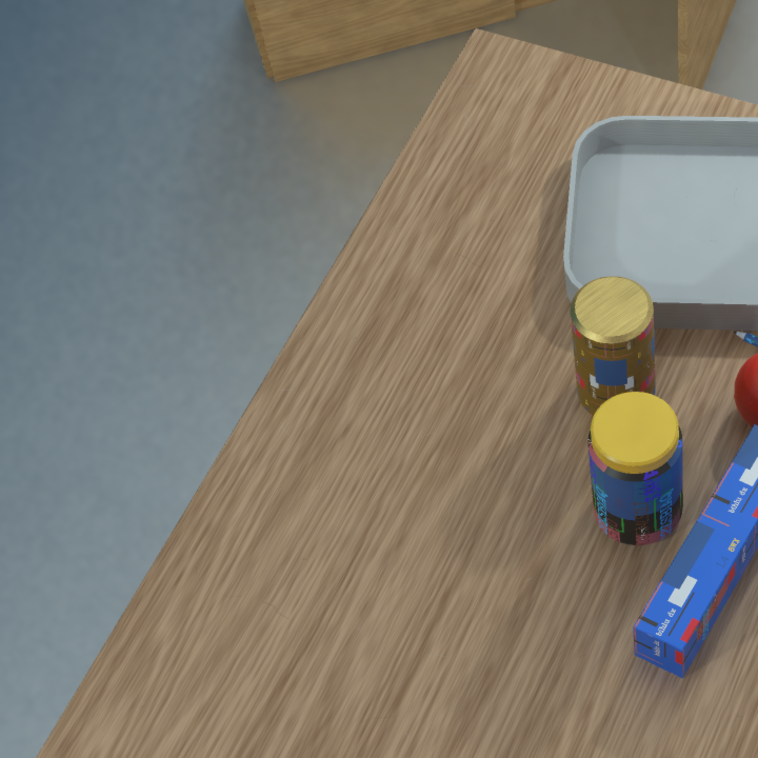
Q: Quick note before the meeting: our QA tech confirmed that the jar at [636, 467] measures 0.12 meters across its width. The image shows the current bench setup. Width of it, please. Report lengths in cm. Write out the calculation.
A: Real span ~ 12.0 cm (given)
Answer: 12.0 cm
